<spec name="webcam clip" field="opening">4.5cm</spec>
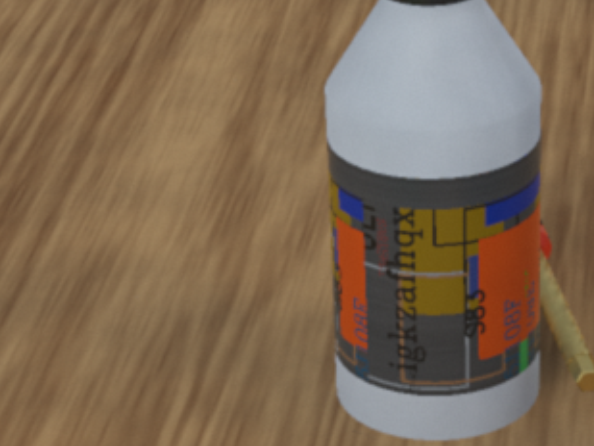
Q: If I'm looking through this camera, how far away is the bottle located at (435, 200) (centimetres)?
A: ~65.8cm
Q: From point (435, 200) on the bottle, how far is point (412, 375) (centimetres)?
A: ~5.7cm
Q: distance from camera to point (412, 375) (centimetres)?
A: ~68.5cm
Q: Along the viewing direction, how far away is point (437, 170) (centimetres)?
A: ~65.4cm
